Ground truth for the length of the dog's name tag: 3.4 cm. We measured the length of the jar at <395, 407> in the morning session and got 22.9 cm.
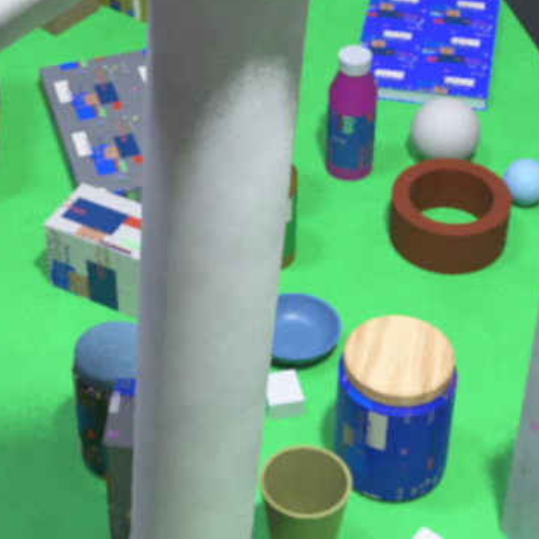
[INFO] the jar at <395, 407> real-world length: 22.9 cm
